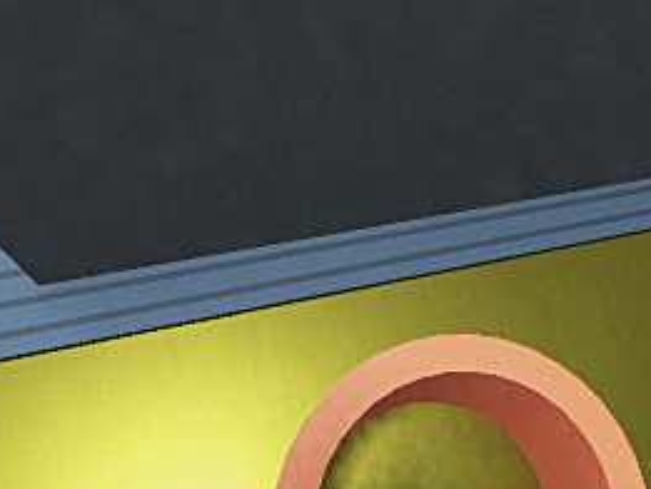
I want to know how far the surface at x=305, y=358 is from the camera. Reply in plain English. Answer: The surface at x=305, y=358 sits about 22.3 centimeters away.
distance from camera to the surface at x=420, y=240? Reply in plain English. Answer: The depth is 97.5 centimeters.
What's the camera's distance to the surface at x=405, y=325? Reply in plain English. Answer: Depth: 22.9 centimeters.
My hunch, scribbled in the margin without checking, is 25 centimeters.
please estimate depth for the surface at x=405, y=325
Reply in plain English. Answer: It's roughly 22.9 centimeters from the lens.
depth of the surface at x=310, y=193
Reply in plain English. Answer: The surface at x=310, y=193 sits about 83.9 centimeters away.
